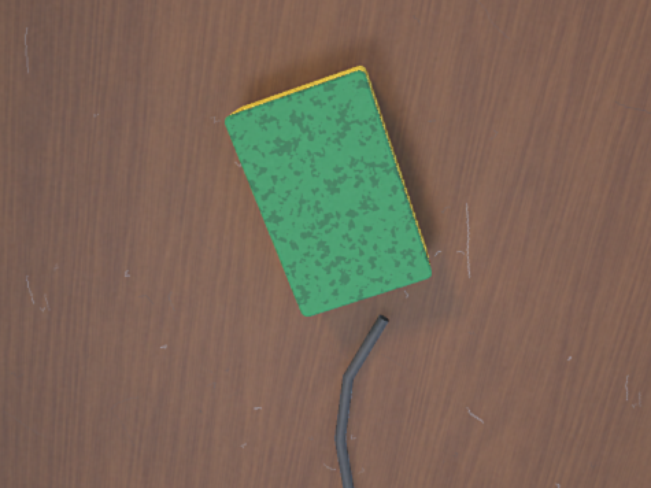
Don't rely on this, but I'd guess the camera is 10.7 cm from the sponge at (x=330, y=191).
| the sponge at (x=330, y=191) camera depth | 33.8 cm. |
